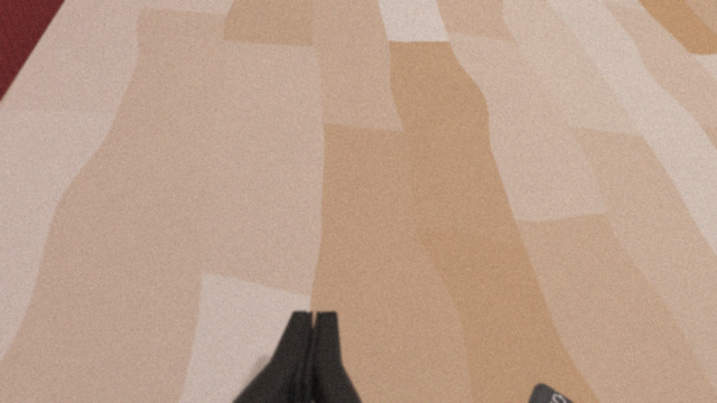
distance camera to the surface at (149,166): 19.8cm
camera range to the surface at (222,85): 23.9cm
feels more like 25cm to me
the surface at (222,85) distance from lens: 23.9cm
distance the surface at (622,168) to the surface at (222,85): 20.1cm
